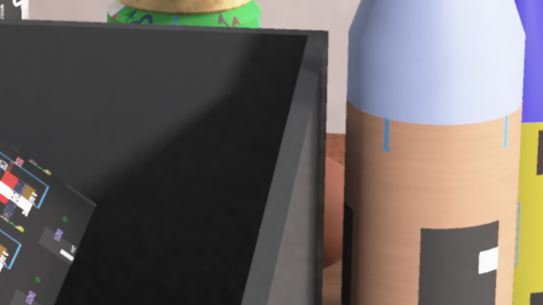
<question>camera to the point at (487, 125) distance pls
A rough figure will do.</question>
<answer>93 cm</answer>
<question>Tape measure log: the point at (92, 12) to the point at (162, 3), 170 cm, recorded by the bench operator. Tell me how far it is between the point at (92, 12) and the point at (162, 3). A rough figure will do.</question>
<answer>170 cm</answer>
